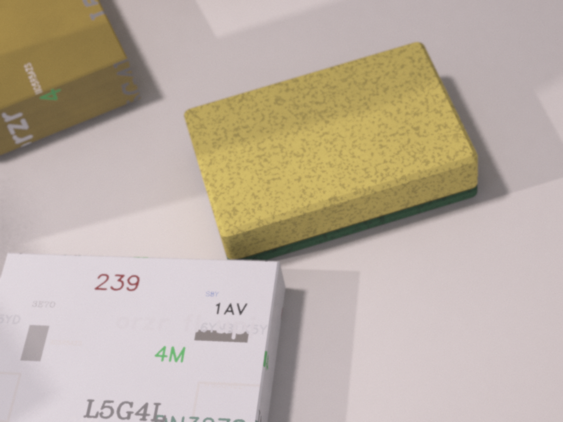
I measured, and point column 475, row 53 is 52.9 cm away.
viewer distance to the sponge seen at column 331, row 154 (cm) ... 47.4
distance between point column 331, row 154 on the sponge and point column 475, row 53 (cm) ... 9.6
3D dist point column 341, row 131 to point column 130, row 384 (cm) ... 13
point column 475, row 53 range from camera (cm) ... 52.9
